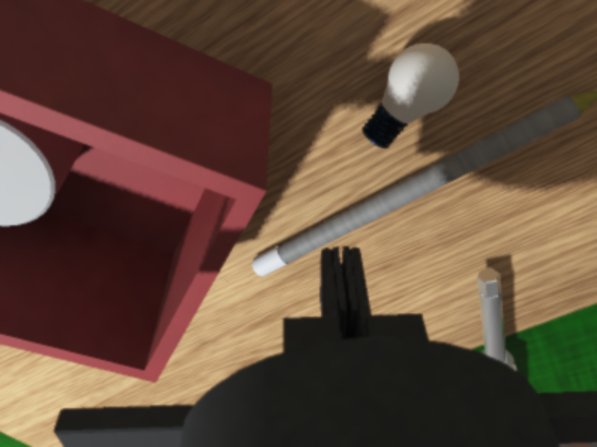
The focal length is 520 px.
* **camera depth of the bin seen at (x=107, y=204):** 20.6 centimeters.
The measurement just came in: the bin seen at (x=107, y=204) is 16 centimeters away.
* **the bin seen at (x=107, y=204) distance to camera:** 16 centimeters.
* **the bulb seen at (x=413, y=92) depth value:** 12.1 centimeters.
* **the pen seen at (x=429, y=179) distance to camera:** 15.1 centimeters.
